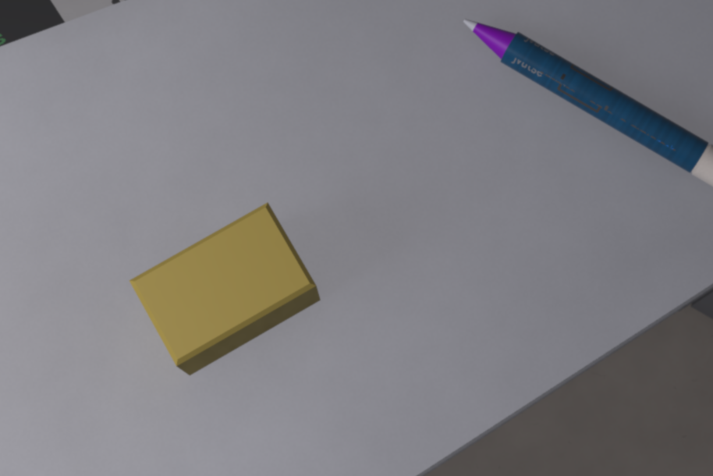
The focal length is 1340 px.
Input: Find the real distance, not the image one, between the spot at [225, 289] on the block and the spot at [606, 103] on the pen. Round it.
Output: About 13 cm
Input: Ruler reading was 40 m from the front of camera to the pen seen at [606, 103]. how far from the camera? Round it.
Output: Roughly 40 cm. The 40 m figure must have the wrong number or unit.
